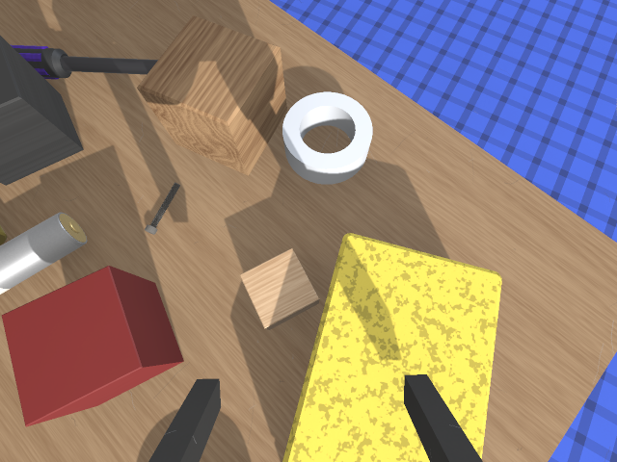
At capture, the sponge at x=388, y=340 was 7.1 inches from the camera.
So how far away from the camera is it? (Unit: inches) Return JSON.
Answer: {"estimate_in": 7.1}
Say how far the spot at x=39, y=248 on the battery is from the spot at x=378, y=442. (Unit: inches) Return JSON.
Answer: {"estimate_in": 9.5}
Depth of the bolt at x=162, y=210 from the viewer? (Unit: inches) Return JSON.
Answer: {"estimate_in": 10}
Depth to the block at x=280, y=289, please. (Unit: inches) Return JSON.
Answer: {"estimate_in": 8.4}
